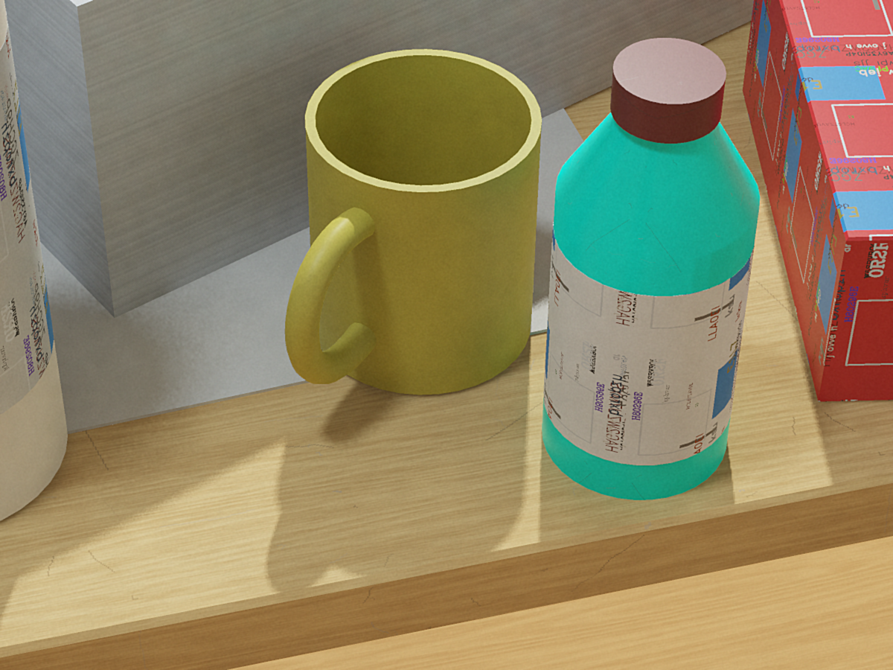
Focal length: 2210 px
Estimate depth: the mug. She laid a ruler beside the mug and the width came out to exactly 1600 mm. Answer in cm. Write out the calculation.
1600 mm can't be right, so I'll go by the picture.
Real size ≈ 6.9 cm
Edge pixels: (309, 210), (535, 233)
Size in pixels = √((535 - 309)² + (233 - 210)²) = 227 px
Distance = focal length · real size / size in pixels = 2210 · 6.9 / 227 = 67.2 cm
